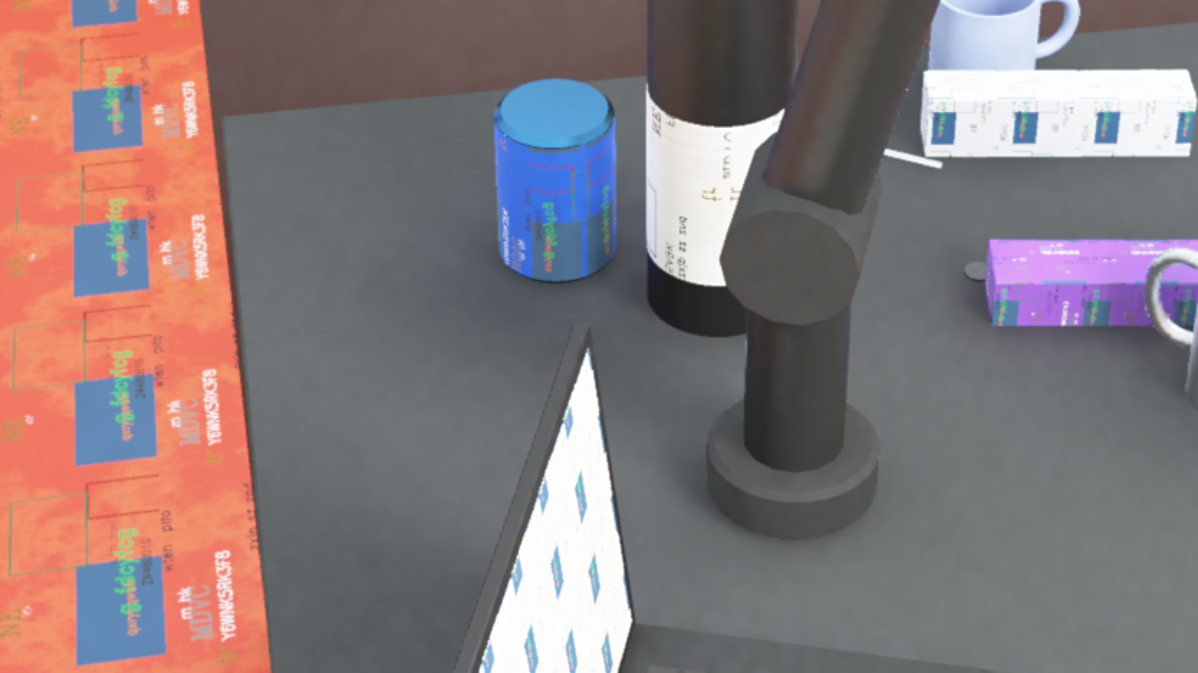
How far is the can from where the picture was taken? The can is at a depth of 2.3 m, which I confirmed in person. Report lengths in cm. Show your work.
Depth: about 230.0 cm, as given
So the depth is 230.0 cm.
